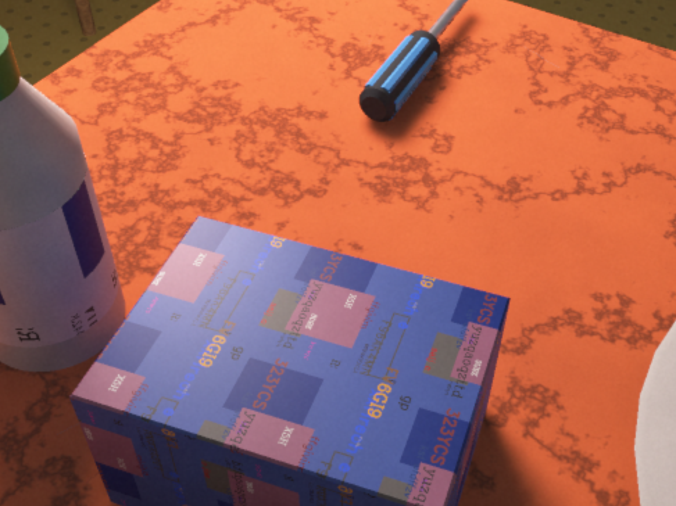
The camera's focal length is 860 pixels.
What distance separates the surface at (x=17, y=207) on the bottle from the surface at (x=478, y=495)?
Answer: Roughly 17.6 centimetres
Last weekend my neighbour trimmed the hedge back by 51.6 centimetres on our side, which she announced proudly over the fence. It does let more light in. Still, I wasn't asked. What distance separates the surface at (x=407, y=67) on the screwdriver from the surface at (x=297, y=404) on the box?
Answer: Roughly 23.8 centimetres
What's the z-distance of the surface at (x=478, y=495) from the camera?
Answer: Roughly 28.9 centimetres
